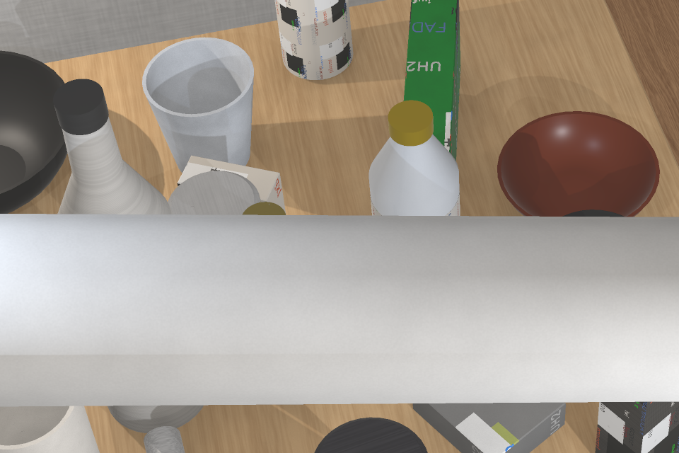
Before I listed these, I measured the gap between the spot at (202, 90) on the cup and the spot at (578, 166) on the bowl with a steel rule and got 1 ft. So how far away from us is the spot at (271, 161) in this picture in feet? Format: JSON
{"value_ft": 4.4}
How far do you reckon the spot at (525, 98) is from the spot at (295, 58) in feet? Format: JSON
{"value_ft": 0.6}
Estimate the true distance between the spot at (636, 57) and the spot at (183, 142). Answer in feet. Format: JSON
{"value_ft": 5}
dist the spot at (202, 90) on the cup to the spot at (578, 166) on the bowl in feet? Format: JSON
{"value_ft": 1}
